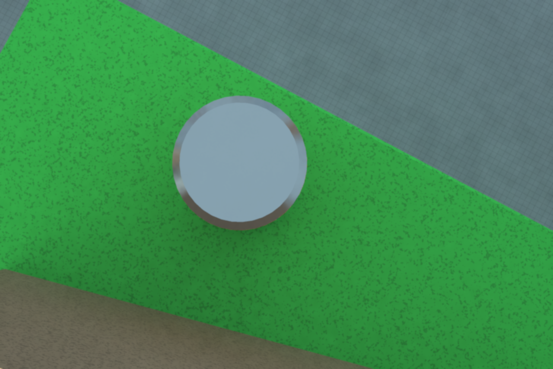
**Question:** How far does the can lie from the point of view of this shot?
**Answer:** 372 millimetres

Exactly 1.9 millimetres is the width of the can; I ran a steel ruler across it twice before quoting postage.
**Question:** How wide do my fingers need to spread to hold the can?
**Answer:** I think there's been a mix-up: it looks like 65 millimetres, not 1.9 millimetres.

